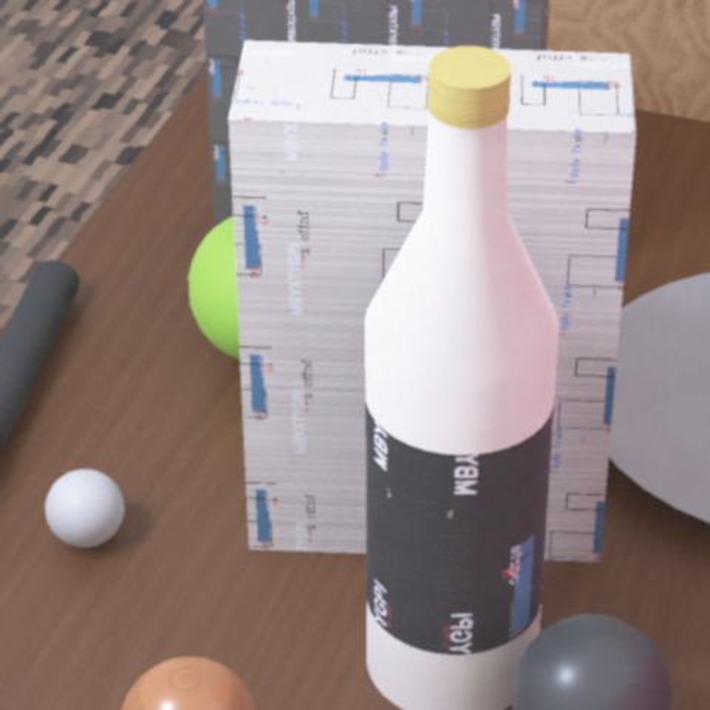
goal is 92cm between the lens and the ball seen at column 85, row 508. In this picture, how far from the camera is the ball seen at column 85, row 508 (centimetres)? 100.5cm.
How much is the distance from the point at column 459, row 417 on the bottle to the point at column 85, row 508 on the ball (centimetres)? 23.9cm.
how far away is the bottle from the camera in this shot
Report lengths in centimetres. 84.5cm.
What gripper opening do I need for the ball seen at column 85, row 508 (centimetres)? 3.5cm.
